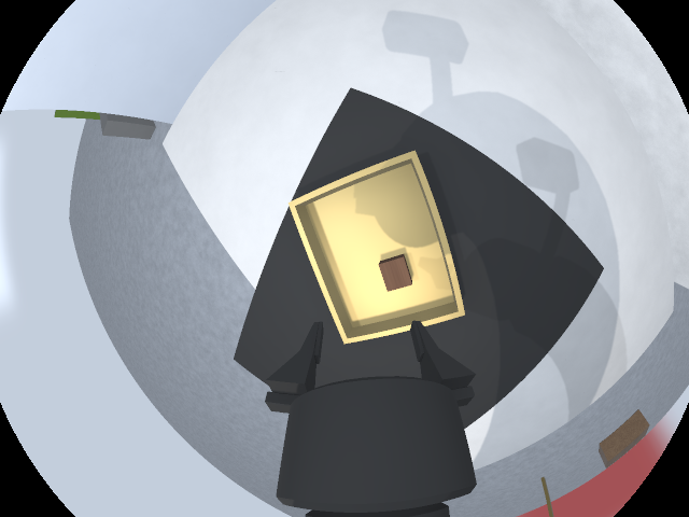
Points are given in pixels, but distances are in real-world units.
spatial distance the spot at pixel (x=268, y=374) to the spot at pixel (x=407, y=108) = 407 mm.
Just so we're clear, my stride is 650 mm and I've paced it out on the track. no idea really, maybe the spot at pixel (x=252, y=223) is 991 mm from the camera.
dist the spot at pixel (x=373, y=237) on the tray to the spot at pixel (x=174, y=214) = 1386 mm.
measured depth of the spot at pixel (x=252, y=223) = 271 mm.
